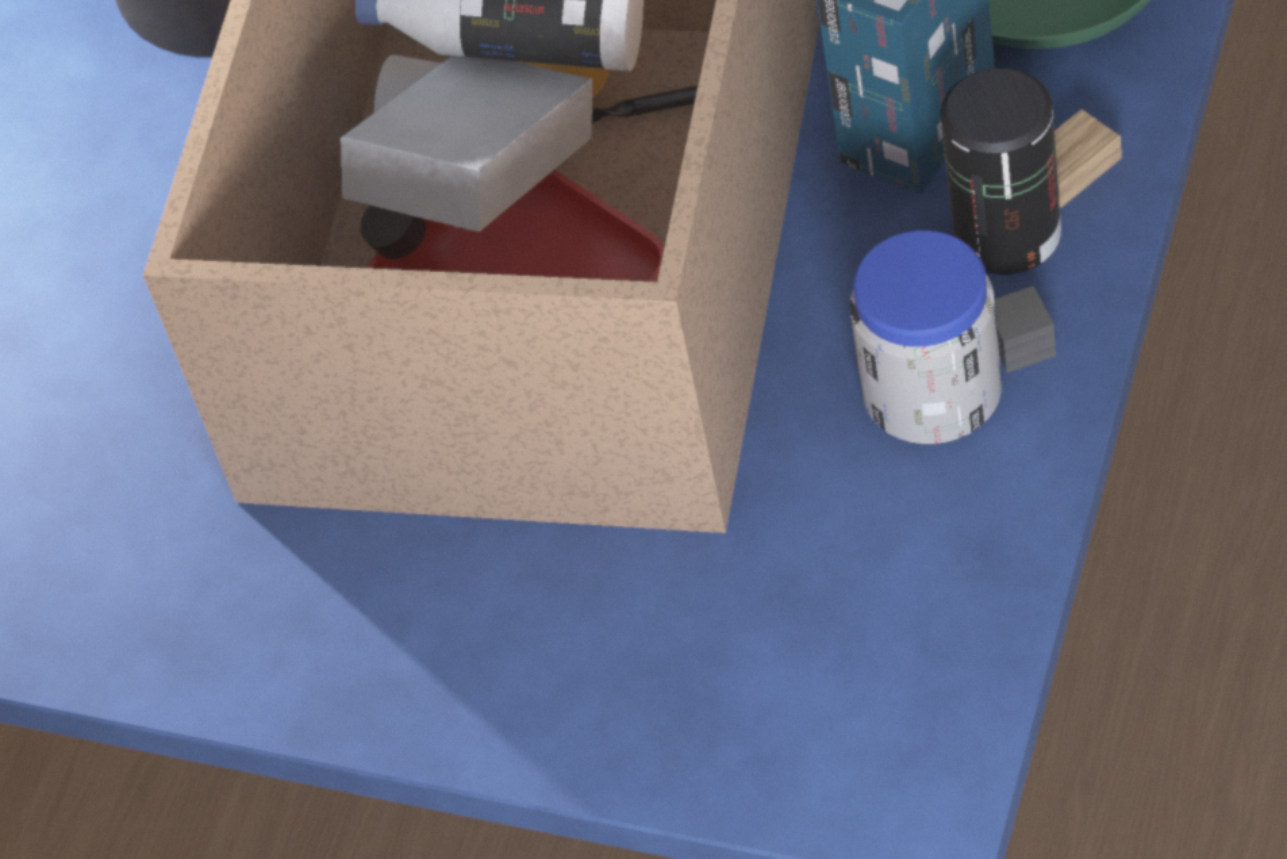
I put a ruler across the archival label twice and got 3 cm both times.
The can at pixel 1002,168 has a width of 7 cm.
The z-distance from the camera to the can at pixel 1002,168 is 200 cm.
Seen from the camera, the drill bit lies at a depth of 219 cm.
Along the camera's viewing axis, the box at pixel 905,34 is 202 cm out.
